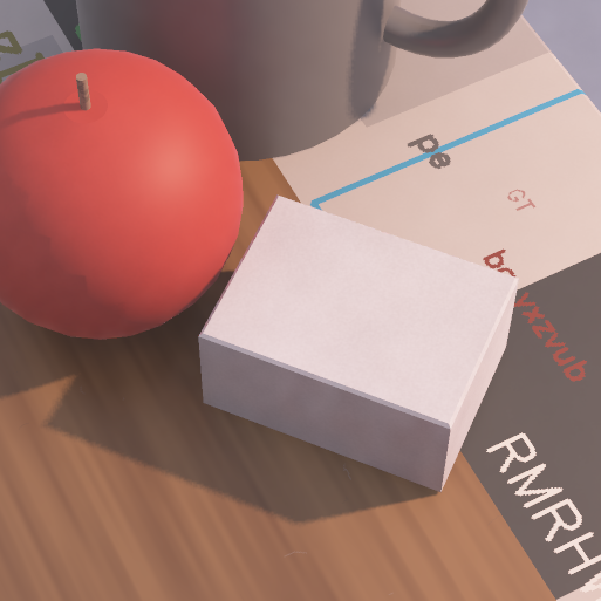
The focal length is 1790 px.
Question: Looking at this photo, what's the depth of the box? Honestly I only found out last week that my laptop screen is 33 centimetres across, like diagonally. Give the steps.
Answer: Actual size ≈ 6.8 cm
Opposite edges: (225, 289), (487, 388)
Size in the image = √((487 − 225)² + (388 − 289)²) = 280 px
Depth = focal length × actual size ÷ size in the image = 1790 × 6.8 ÷ 280 = 43.5 cm
